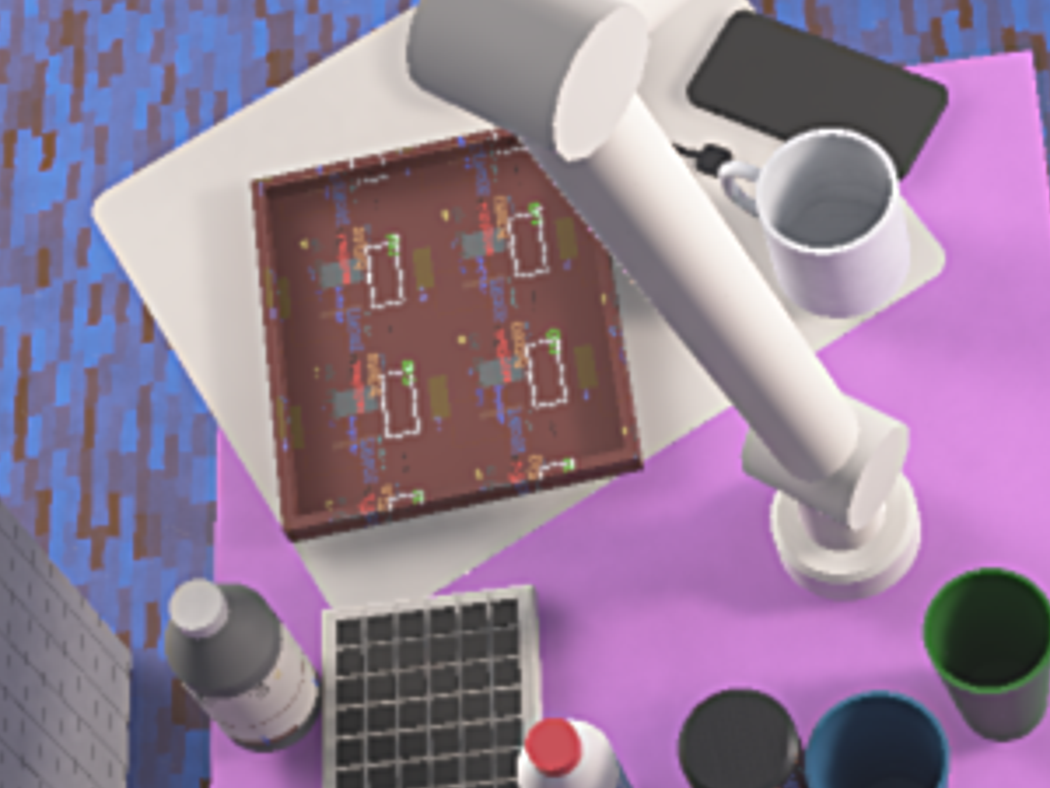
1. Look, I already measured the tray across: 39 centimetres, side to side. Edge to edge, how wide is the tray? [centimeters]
39 centimetres wide.
